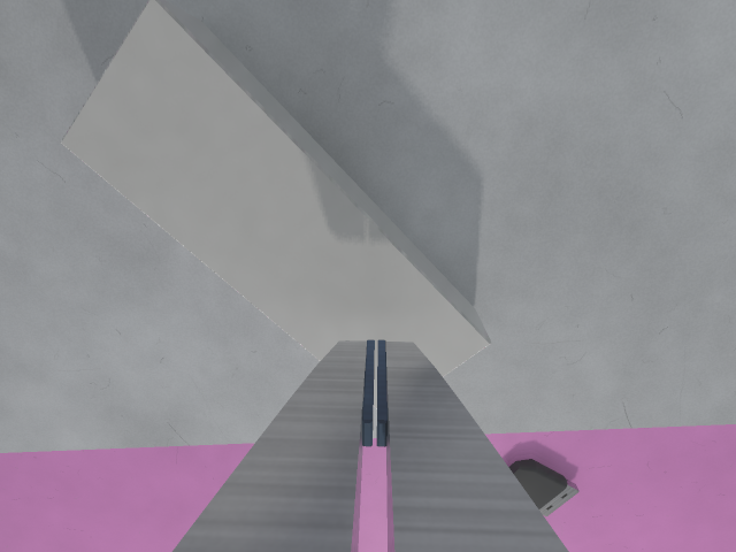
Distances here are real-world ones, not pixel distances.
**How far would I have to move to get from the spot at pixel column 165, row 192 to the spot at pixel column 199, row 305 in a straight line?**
6 cm

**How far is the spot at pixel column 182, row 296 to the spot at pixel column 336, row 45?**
11 cm

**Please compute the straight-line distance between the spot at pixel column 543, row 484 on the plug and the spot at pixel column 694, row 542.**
10 cm

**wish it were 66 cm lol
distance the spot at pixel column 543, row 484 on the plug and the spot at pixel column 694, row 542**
10 cm

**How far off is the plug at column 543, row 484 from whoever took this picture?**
17 cm

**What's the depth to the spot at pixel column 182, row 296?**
15 cm

